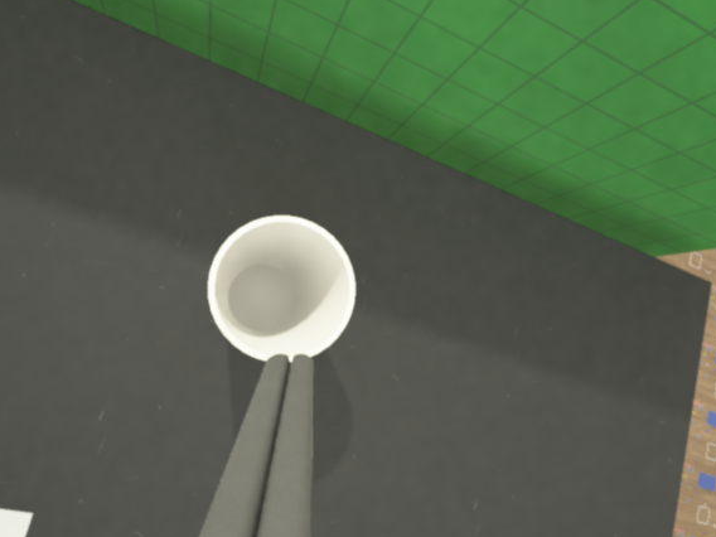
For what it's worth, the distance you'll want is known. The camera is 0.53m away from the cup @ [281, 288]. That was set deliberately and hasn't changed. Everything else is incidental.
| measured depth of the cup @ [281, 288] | 0.53m |
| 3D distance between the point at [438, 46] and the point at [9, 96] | 0.42m |
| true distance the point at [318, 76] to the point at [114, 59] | 0.23m |
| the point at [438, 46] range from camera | 0.5m |
